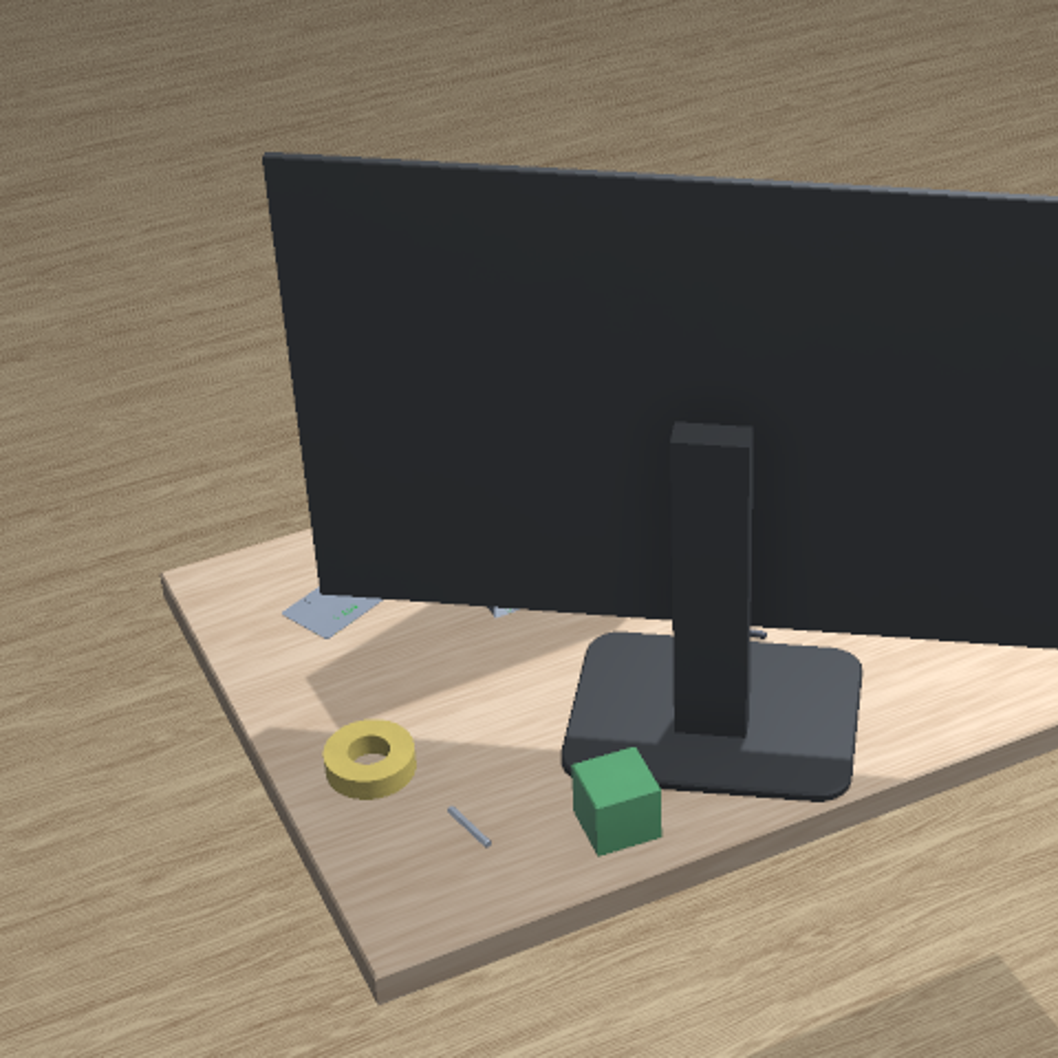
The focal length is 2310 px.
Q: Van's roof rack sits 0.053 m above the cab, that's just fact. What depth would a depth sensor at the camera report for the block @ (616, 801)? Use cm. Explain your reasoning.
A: Real size ≈ 6.4 cm
Opposite edges: (576, 813), (657, 789)
Size in the image = √((657 - 576)² + (813 - 789)²) = 84 px
Distance from the camera = focal length × real size / size in the image = 2310 × 6.4 / 84 = 176.0 cm
